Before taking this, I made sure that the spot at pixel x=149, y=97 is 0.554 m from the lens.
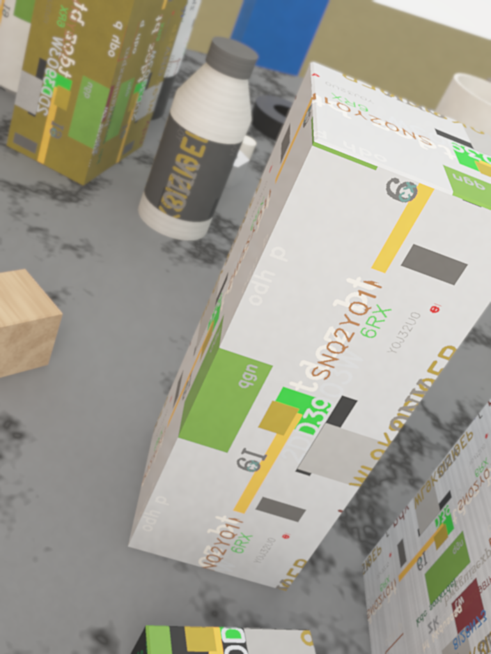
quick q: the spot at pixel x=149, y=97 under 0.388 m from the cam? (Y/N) N
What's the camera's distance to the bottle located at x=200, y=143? The depth is 0.467 m.
